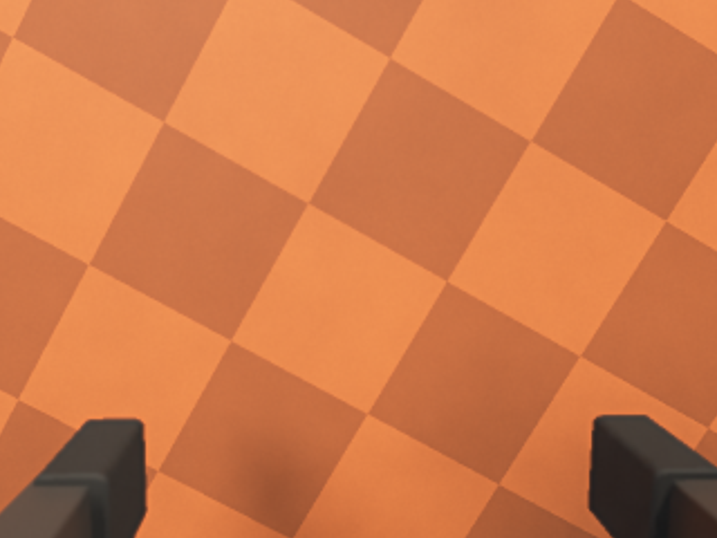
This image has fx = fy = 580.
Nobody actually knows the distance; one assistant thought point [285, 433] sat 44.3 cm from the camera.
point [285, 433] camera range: 15.1 cm
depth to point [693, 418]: 15.9 cm
